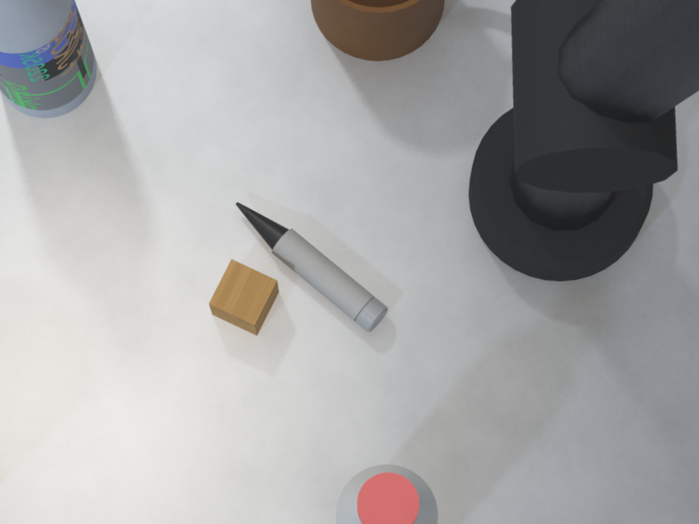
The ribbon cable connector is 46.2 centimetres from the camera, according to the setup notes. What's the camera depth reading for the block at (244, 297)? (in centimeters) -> 116.4
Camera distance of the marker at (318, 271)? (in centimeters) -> 117.8
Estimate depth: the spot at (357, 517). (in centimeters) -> 103.4
